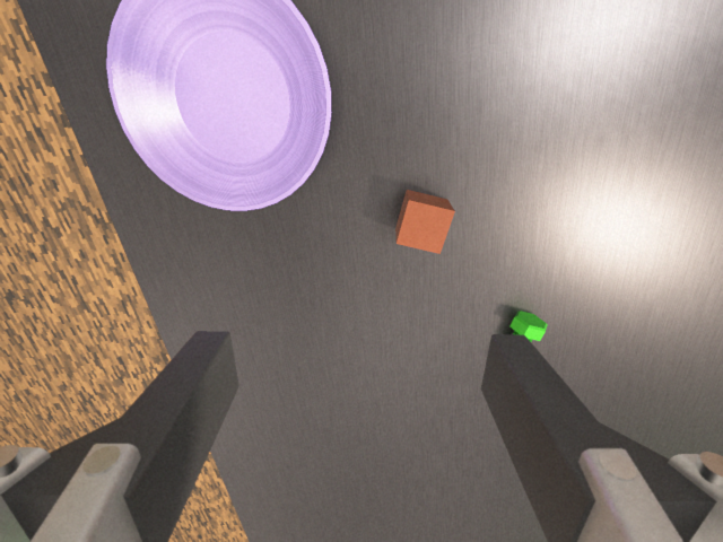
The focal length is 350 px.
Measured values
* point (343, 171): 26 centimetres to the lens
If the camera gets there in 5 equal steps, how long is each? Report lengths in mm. 52 mm
